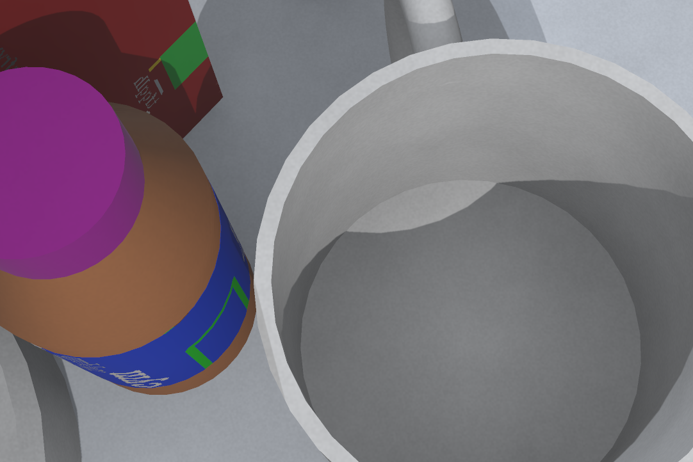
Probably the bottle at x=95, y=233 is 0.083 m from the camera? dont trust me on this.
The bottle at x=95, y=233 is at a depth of 0.147 m.
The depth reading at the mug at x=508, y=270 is 0.243 m.
